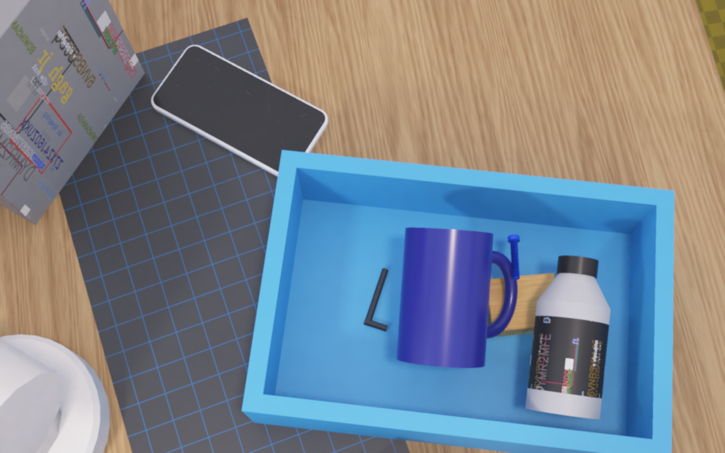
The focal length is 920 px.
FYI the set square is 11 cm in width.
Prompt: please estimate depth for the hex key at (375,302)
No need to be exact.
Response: The hex key at (375,302) is at a depth of 74 cm.

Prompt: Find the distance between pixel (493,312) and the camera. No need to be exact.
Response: The camera is separated from pixel (493,312) by 72 cm.

